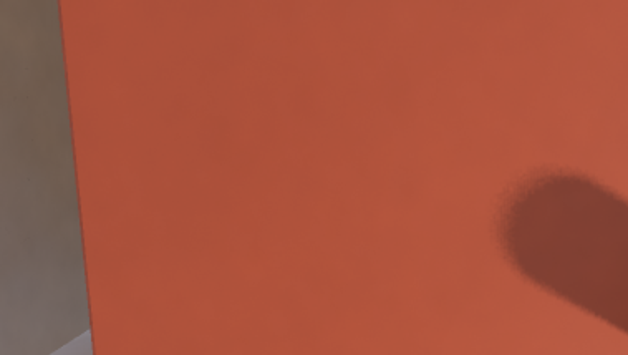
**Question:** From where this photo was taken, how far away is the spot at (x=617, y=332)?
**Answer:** Roughly 21.8 centimetres.

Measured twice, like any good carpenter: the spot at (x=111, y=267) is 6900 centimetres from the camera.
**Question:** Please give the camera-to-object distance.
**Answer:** I think there's been a mix-up: it looks like 23.8 centimetres, not 6900 centimetres.

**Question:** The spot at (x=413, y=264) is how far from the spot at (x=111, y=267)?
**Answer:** ~10.6 centimetres

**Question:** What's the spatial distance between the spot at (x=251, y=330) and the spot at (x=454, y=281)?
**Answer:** Roughly 7.5 centimetres.

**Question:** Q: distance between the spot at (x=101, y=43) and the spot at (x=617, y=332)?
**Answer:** Approximately 20.3 centimetres.

